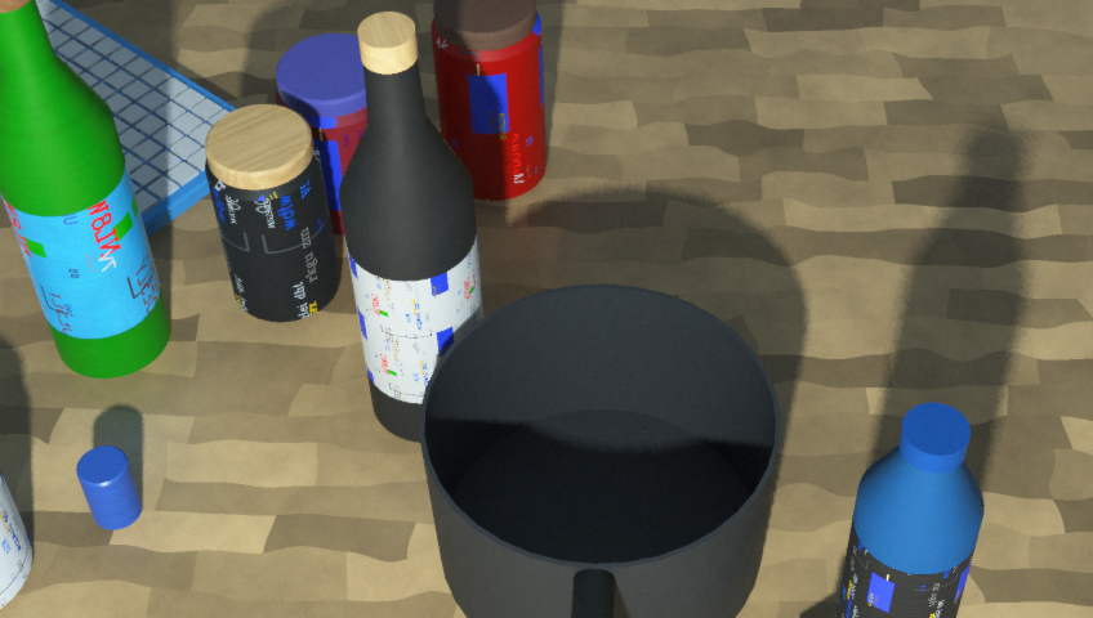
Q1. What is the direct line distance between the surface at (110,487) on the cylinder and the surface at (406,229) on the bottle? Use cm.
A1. 24.5 cm

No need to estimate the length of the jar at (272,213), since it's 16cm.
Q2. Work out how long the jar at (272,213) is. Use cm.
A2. It's 16 cm long.

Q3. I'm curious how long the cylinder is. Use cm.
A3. It's 5.6 cm long.

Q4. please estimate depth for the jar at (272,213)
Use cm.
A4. Depth: 119.1 cm.

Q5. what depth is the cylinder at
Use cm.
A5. The depth is 112.8 cm.

